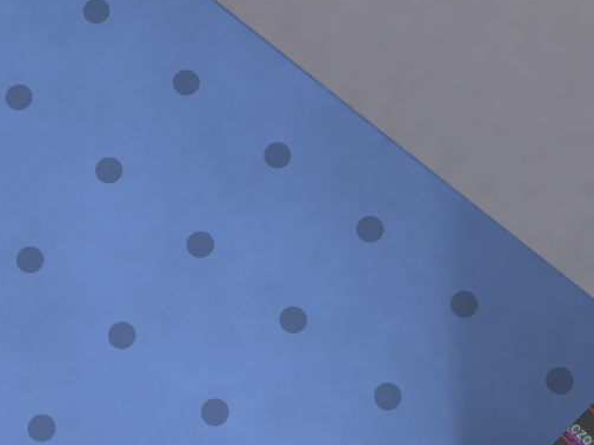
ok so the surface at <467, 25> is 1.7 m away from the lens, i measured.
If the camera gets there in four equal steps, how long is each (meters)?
0.425 m.
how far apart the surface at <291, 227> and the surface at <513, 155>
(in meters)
0.685 m.
